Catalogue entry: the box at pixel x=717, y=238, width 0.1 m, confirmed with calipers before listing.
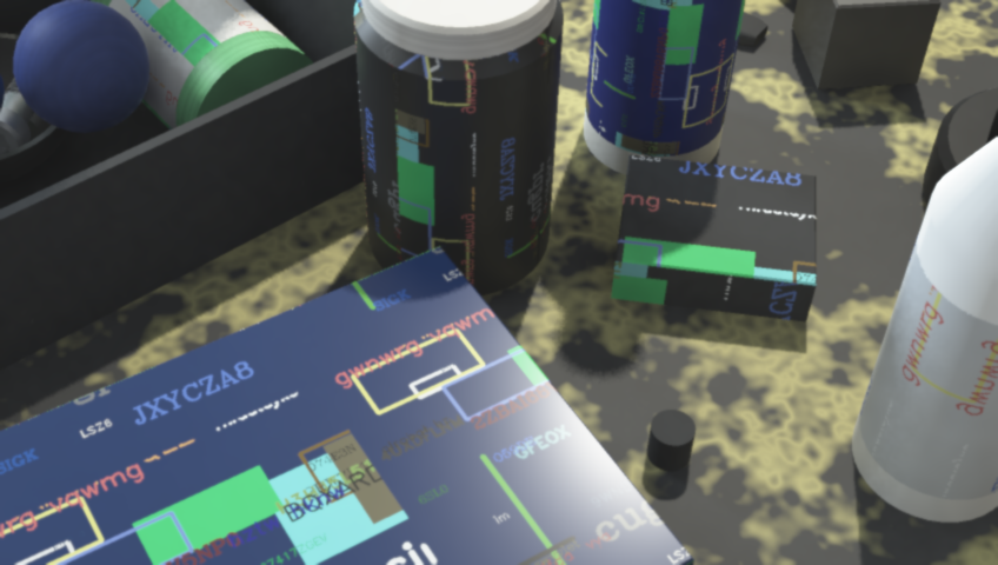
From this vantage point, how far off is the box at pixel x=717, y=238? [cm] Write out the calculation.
Real size ≈ 10.0 cm, as given
Edges: (620, 225), (816, 249)
Size in pixels = √((816 - 620)² + (249 - 225)²) = 197 px
Focal length ≈ 1440 px
Distance = focal length × real size / size in pixels = 1440 × 10.0 / 197 = 73.1 cm
